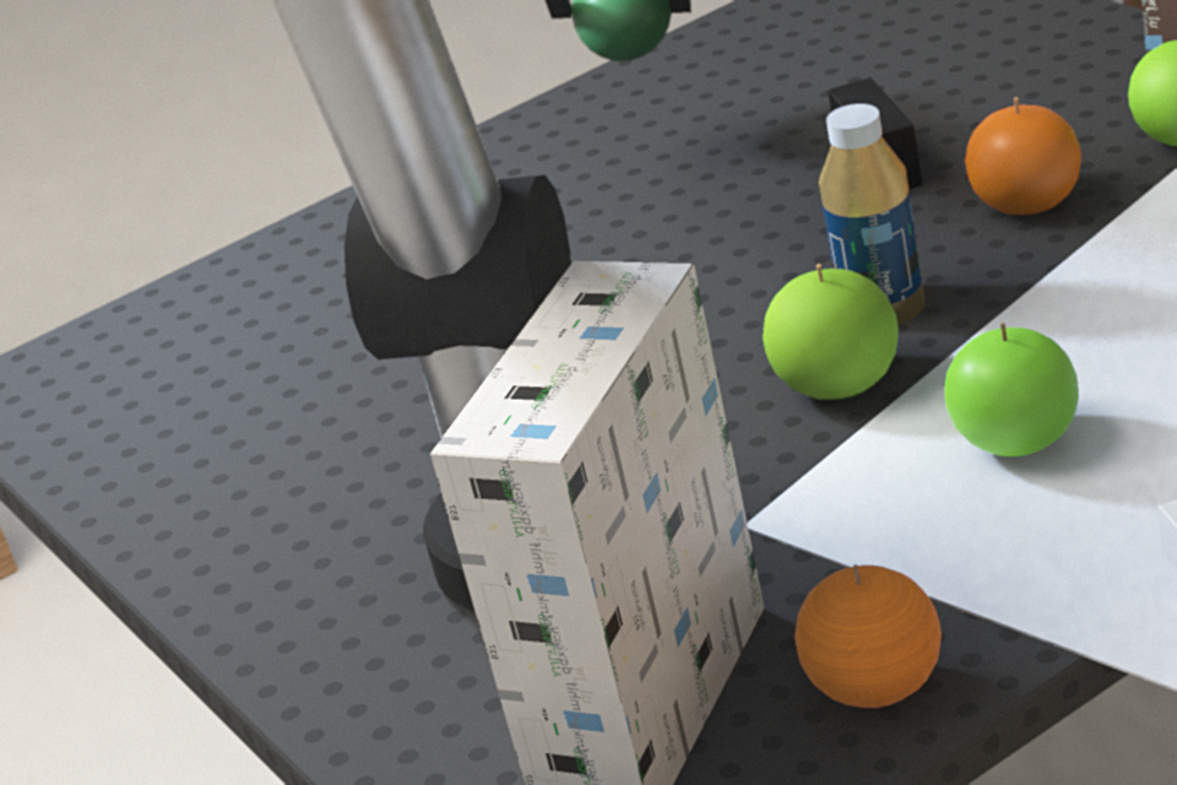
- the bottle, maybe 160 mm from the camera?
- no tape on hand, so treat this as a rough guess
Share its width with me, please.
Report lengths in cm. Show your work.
Depth ≈ 137.6 cm
Edges: (825, 222), (910, 209)
Apparent span = √((910 - 825)² + (222 - 209)²) = 86 px
Focal length ≈ 2370 px
Real span = depth · apparent span / focal length = 137.6 · 86 / 2370 = 5.0 cm
